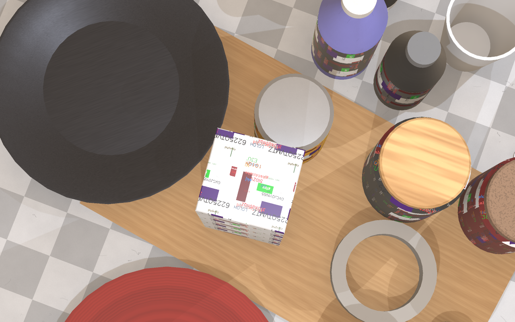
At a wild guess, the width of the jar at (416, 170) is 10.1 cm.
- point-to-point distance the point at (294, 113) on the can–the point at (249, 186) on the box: 12.3 cm
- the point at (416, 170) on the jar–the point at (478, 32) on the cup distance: 22.5 cm
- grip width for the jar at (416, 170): 8.8 cm
